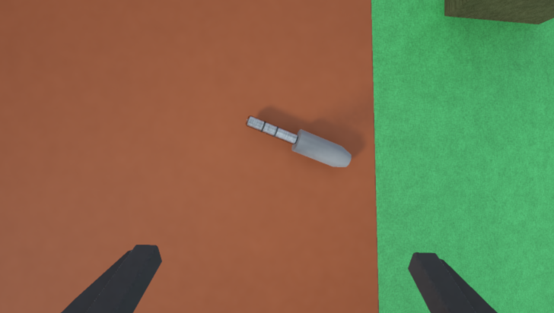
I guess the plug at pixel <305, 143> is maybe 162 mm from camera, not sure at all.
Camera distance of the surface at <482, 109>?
1198 mm

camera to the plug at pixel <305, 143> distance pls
135 mm

